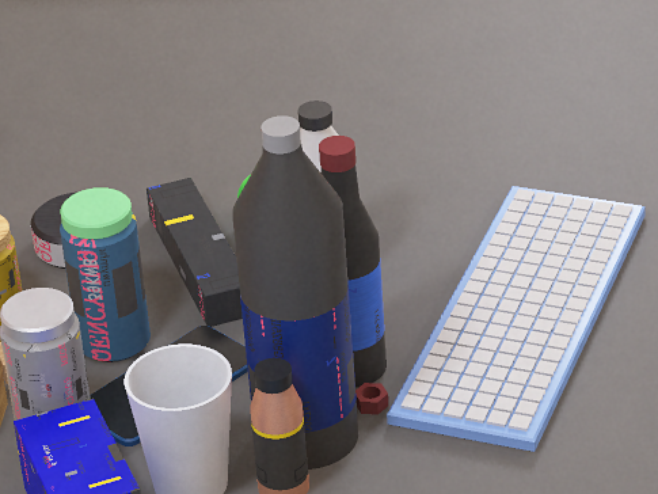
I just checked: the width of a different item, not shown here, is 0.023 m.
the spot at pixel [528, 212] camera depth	2.4 m
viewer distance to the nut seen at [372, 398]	2.21 m
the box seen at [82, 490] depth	2.02 m
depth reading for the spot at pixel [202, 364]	2.11 m
